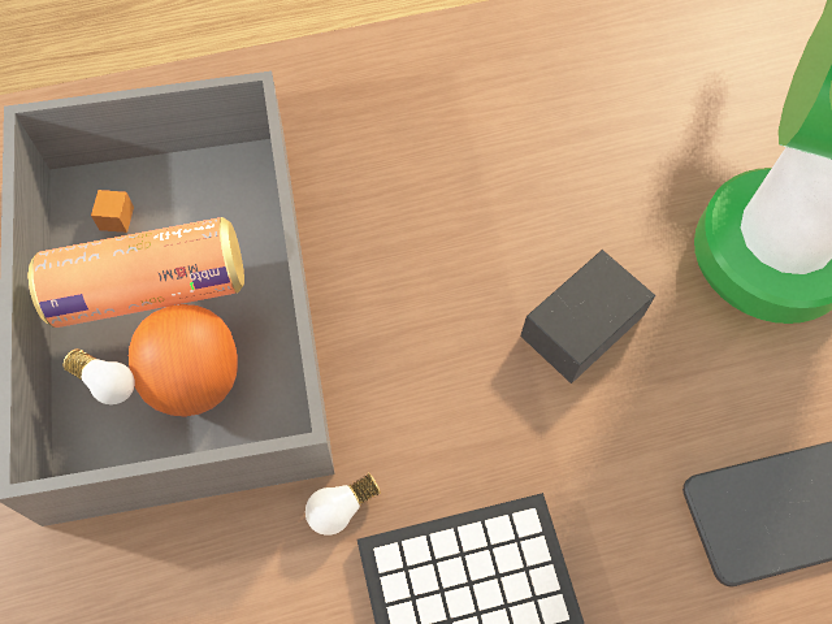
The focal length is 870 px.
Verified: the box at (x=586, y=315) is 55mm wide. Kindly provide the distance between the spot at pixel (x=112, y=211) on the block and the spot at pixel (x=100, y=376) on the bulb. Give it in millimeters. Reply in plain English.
I get 166mm.

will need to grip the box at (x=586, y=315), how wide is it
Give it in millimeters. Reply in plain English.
From what you told me, 55mm.

